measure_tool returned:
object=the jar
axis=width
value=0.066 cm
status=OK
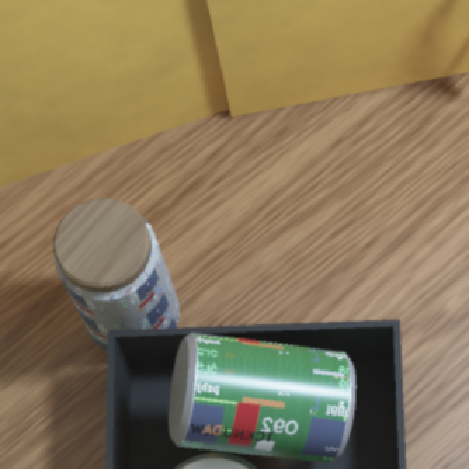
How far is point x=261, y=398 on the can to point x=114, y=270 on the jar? Roughly 0.129 metres.
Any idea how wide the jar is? That 0.066 cm doesn't fit this picture. I'd estimate 0.066 metres.
